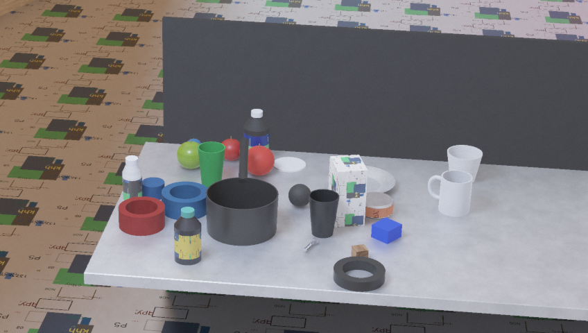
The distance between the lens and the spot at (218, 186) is 3 meters.
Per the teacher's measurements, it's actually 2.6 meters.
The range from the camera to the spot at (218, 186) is 2.6 meters.
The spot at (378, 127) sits 3.2 meters from the camera.
